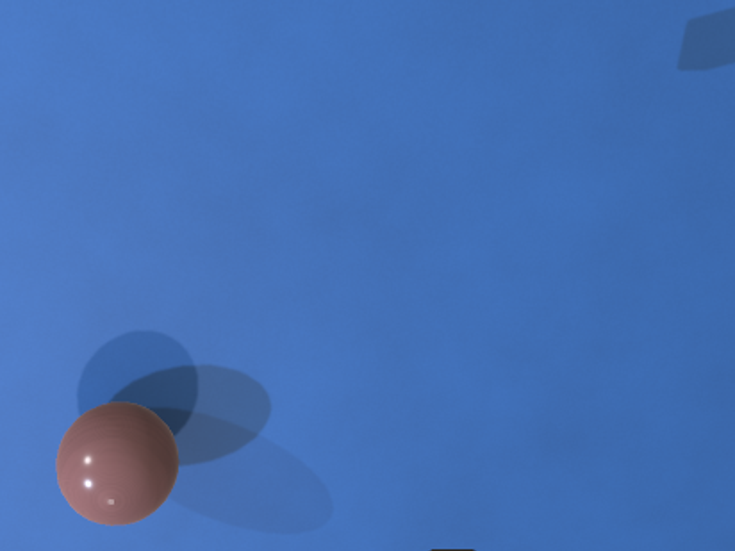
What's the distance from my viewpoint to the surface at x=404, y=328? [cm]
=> about 25 cm
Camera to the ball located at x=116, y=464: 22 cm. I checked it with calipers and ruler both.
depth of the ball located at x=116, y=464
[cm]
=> 22 cm
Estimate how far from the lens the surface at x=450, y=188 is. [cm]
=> about 23.3 cm
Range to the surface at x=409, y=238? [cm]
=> about 23.7 cm
